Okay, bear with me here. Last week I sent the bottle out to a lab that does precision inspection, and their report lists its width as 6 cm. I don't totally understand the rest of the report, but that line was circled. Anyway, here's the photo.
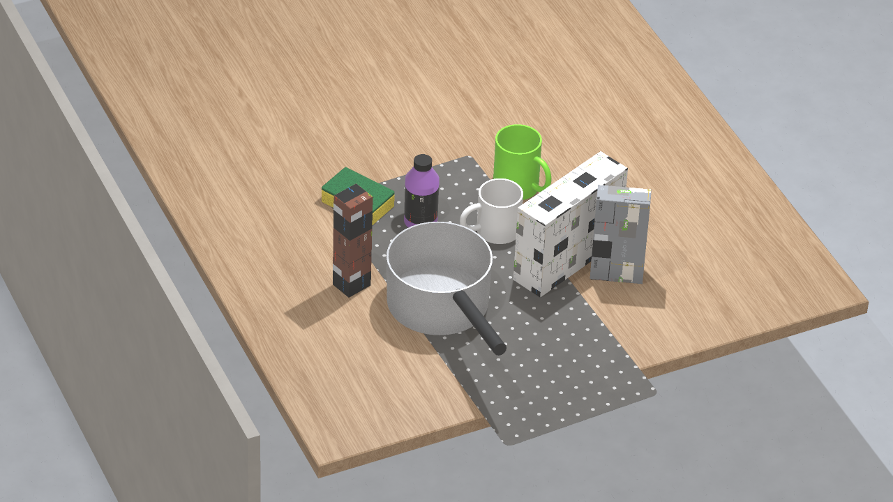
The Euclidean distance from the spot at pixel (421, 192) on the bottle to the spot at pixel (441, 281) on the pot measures 17 cm.
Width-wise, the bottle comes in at 6 cm.
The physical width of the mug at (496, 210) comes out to 8 cm.
